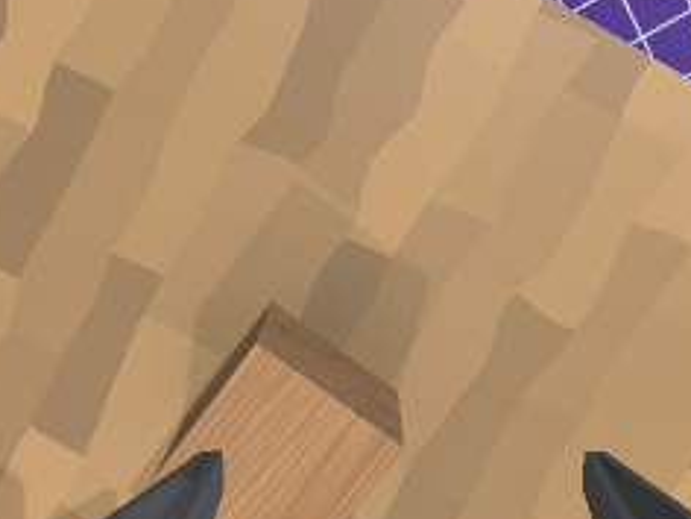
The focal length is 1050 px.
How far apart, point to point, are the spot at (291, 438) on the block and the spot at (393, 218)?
Roughly 0.066 m.
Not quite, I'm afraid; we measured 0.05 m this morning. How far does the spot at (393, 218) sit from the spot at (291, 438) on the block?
0.05 m
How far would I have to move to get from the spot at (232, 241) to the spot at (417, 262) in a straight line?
Straight line: 0.037 m.
